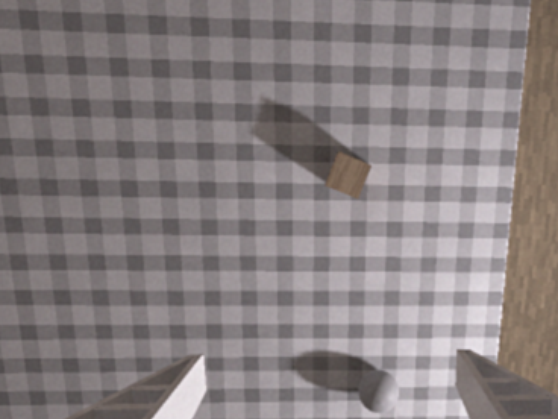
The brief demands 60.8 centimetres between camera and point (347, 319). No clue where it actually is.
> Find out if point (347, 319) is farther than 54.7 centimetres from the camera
No
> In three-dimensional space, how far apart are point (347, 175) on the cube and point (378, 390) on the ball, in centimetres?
20.3
